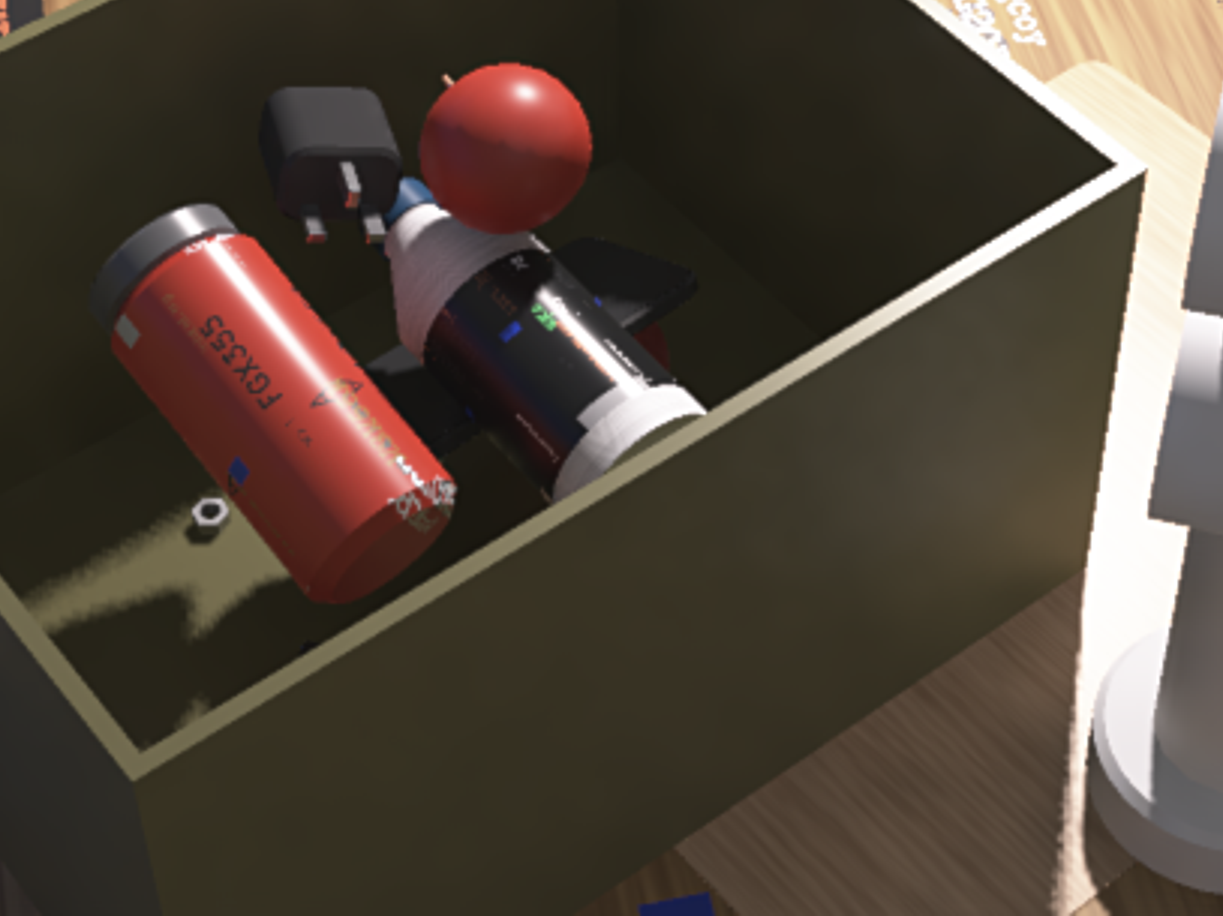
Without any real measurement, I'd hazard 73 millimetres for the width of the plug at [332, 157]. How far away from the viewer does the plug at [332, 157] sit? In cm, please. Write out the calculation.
Actual size ≈ 4.9 cm
Endpoints: (265, 163), (401, 163)
Apparent size = 401 − 265 = 136 px
Focal length ≈ 3050 px
Depth = focal length × actual size ÷ apparent size = 3050 × 4.9 ÷ 136 = 109.9 cm
